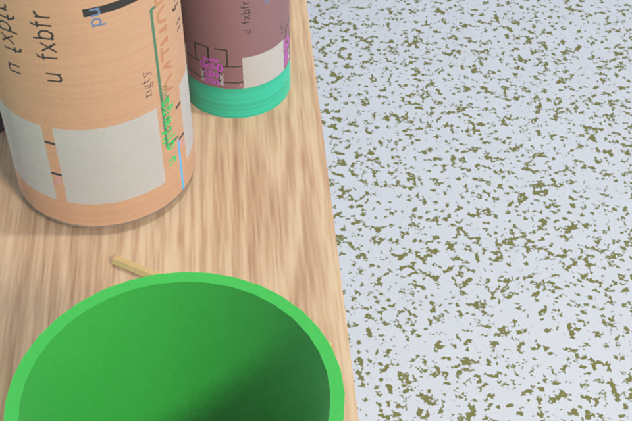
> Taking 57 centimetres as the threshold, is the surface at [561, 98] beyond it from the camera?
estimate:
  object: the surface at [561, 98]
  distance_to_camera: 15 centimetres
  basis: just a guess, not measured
Yes.
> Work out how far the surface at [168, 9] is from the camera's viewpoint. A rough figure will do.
38 centimetres.
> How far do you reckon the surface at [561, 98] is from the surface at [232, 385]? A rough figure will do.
161 centimetres.
